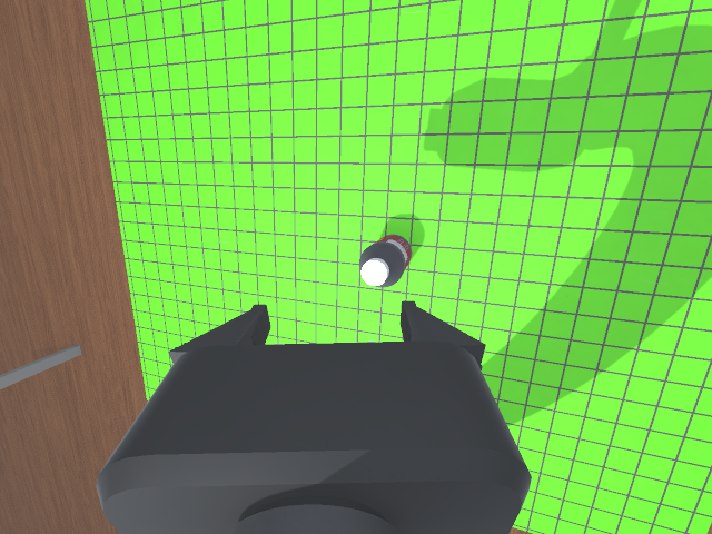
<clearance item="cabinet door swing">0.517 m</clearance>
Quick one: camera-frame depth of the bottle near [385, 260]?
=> ~0.346 m
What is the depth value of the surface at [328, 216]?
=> ~0.471 m
